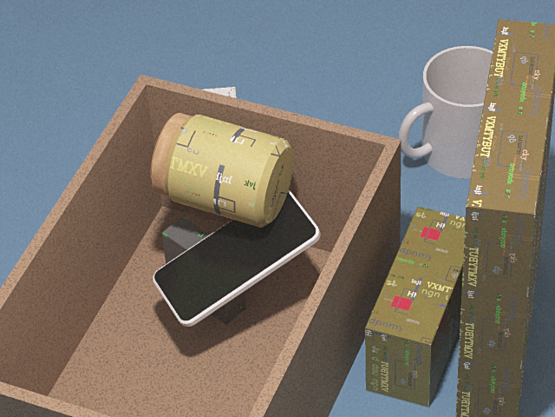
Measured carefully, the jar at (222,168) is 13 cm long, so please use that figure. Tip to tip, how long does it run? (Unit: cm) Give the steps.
Physical size = 13.0 cm (from the question)
There's nothing to calculate: the length is 13.0 cm.
